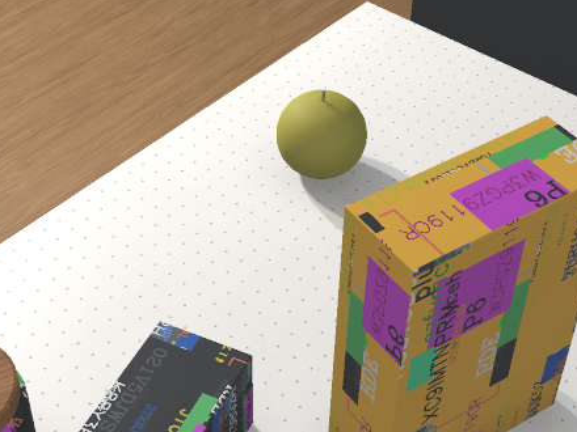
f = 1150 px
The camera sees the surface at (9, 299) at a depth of 86.7 centimetres.
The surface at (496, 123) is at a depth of 103.8 centimetres.
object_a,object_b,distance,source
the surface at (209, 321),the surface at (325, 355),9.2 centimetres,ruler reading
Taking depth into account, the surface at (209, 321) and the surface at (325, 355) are 9.2 centimetres apart.
